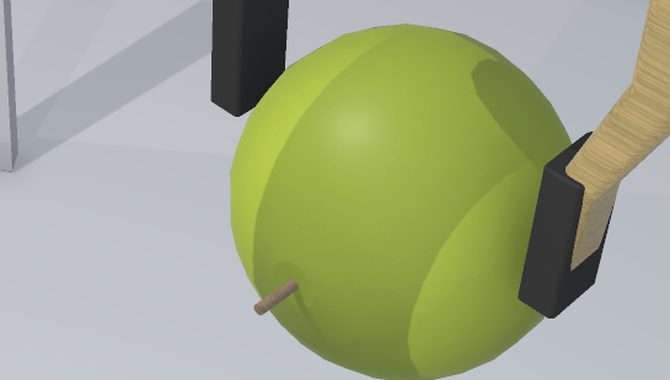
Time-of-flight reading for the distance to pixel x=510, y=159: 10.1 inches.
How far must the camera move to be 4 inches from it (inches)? 6.1 inches
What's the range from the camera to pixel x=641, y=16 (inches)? 75 inches
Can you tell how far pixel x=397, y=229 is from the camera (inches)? 9.9 inches
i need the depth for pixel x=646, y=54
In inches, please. 8.4 inches
